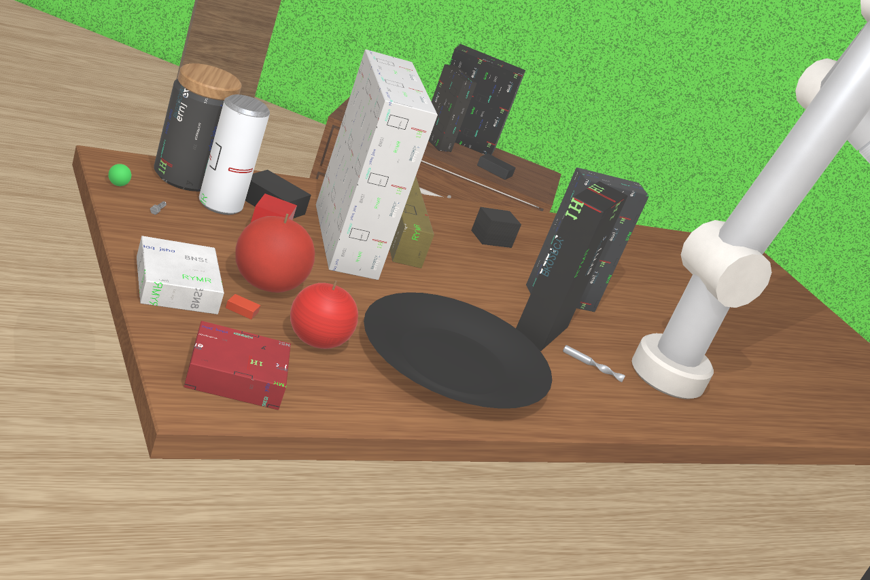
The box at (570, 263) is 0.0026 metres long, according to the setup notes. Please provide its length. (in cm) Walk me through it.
0.0026 metres can't be right, so I'll go by the picture.
Depth: about 126.0 cm
Edge pixels: (533, 342), (605, 184)
Apparent span = sqrt((605 - 533)^2 + (342 - 184)^2) = 174 px
Focal length: about 1100 px
True span = depth * apparent span / focal length = 126.0 * 174 / 1100 = 19.9 cm
